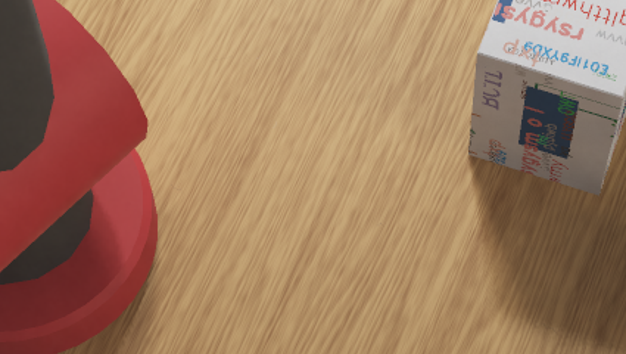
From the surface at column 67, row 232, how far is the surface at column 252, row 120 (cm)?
~14.1 centimeters
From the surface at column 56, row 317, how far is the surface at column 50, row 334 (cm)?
~0.9 centimeters
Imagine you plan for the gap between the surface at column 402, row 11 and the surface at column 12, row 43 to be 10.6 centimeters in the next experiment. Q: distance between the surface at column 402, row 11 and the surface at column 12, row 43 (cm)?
~33.4 centimeters
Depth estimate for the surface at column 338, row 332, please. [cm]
~89.7 centimeters
